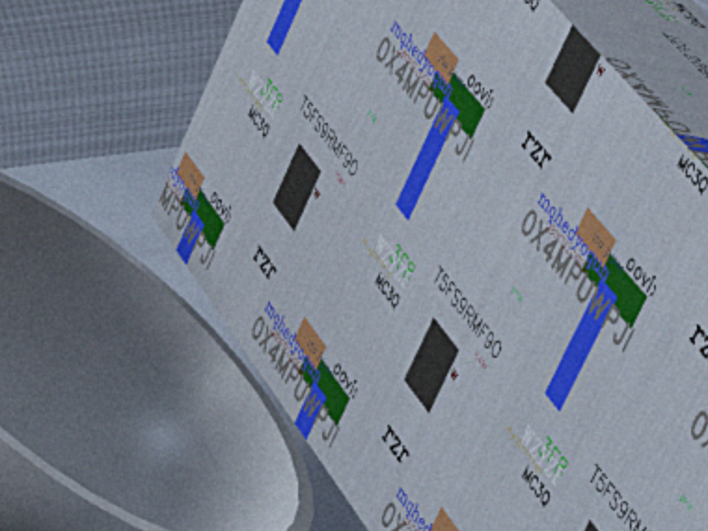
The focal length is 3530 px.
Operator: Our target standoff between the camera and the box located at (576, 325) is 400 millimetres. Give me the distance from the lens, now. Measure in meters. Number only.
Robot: 0.494
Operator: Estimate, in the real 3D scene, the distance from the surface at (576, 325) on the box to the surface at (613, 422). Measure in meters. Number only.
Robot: 0.017
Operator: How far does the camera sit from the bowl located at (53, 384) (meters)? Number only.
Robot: 0.581
